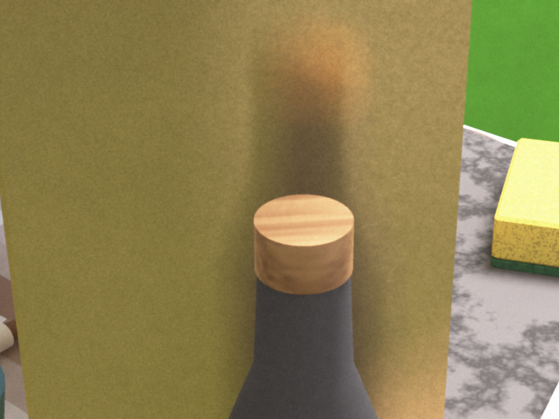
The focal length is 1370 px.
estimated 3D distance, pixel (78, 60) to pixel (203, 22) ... 4.4 cm
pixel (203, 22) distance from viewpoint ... 44.2 cm
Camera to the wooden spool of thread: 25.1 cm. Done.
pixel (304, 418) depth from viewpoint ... 42.5 cm
